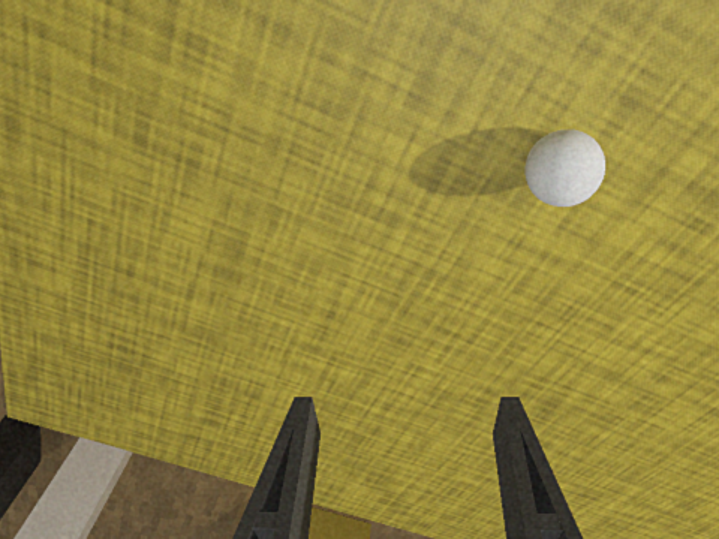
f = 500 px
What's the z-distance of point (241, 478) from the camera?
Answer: 39.9 cm
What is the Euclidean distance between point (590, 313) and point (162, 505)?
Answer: 263 cm
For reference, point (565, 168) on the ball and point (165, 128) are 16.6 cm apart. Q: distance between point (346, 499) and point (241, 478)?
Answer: 8.4 cm
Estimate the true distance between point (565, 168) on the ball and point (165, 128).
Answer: 16.6 cm
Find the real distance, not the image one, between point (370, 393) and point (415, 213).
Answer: 13.6 cm
